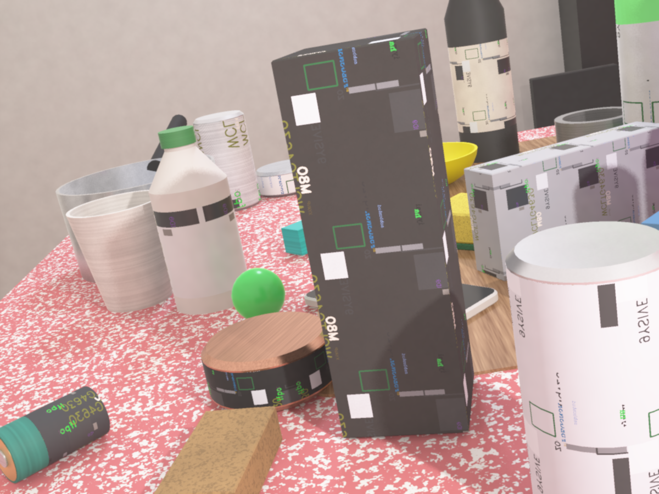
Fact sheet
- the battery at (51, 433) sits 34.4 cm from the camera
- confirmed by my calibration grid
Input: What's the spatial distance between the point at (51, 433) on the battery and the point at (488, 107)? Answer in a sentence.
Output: Taking depth into account, the point at (51, 433) on the battery and the point at (488, 107) are 52.9 cm apart.
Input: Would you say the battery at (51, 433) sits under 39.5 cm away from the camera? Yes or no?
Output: Yes.
